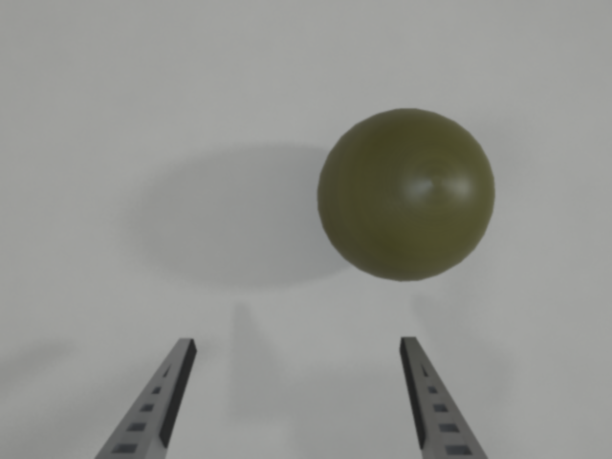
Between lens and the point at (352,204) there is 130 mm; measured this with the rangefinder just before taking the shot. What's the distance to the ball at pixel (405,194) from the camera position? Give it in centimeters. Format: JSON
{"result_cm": 12.2}
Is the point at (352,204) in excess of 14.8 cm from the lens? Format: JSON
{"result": false}
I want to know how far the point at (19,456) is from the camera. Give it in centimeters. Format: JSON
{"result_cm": 16.7}
